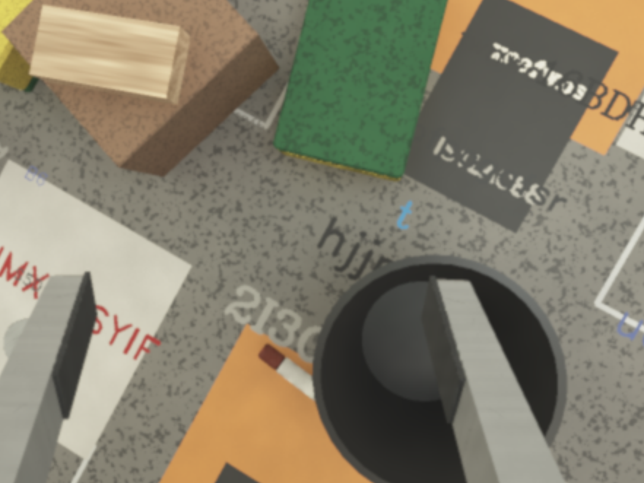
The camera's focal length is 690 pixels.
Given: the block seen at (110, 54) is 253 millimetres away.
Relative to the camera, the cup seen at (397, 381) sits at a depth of 321 millimetres.
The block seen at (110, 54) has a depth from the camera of 253 millimetres.
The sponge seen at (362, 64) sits 291 millimetres from the camera.
